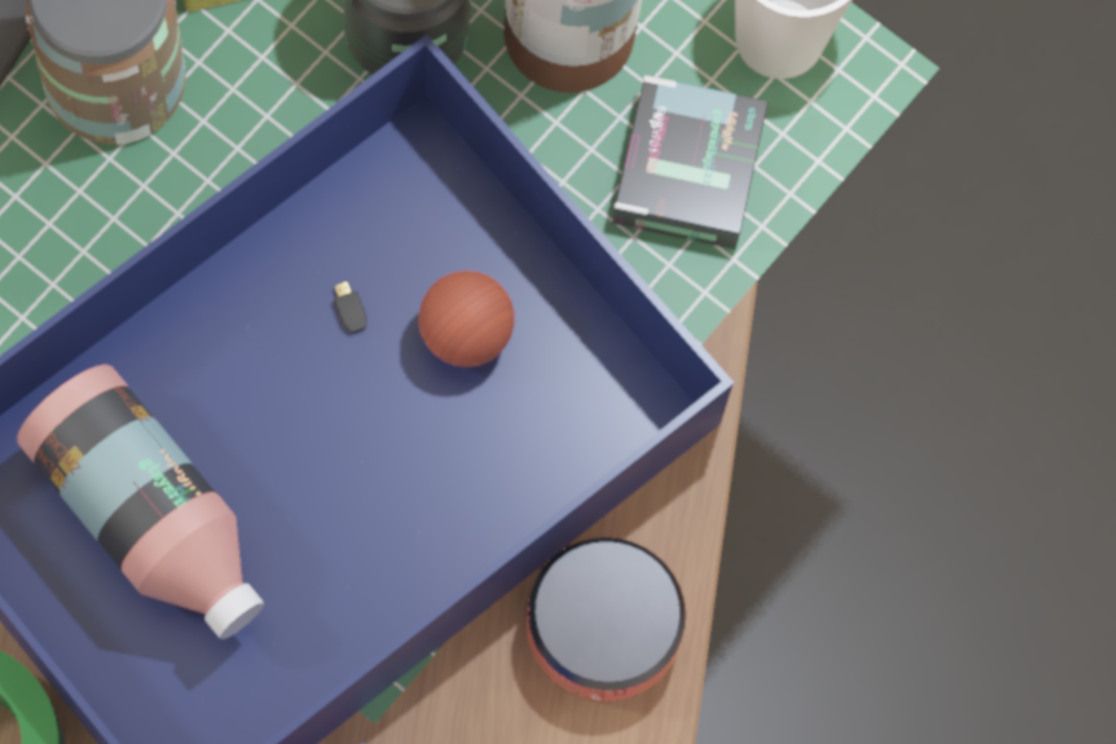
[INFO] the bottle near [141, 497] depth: 1.8 metres.
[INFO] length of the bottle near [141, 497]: 0.16 metres.
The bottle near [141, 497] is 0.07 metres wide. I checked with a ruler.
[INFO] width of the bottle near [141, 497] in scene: 0.07 metres.
